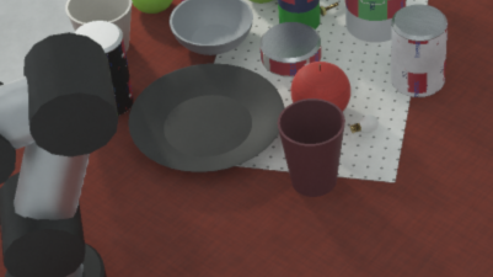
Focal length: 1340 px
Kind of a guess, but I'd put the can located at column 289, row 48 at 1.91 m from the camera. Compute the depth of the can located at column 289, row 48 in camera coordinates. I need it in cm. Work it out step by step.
Actual span ≈ 8.1 cm
Edges: (261, 51), (320, 47)
Span in the image = sqrt((320 - 261)^2 + (51 - 47)^2) = 59 px
Distance = focal length * actual span / span in the image = 1340 * 8.1 / 59 = 184.0 cm
